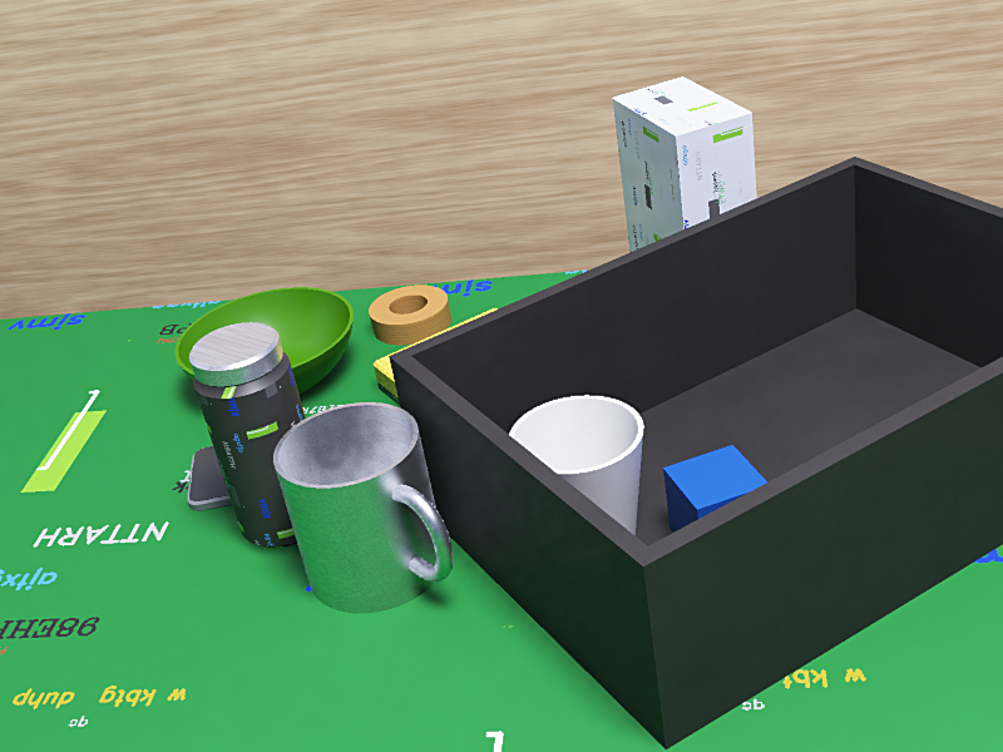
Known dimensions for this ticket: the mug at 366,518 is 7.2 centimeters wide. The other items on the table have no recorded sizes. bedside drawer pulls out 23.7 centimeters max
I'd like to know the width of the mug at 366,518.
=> 7.2 centimeters.
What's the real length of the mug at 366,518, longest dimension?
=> ~11.1 centimeters.
